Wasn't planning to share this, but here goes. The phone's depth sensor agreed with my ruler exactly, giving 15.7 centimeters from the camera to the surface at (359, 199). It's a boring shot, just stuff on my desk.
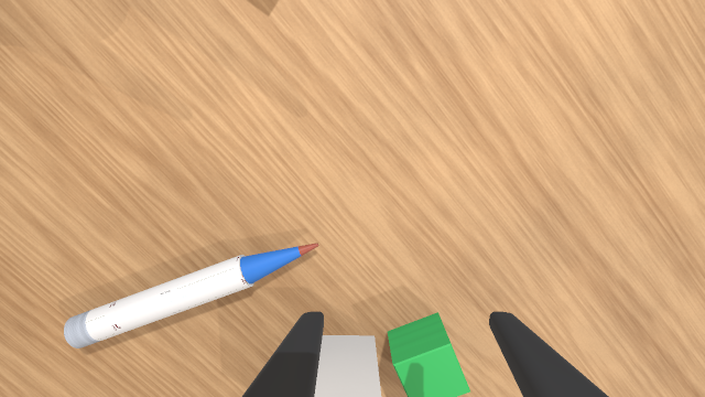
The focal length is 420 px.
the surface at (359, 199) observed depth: 15.7 centimeters
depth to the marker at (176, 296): 15.3 centimeters
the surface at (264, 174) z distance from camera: 15.4 centimeters
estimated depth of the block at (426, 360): 14.9 centimeters
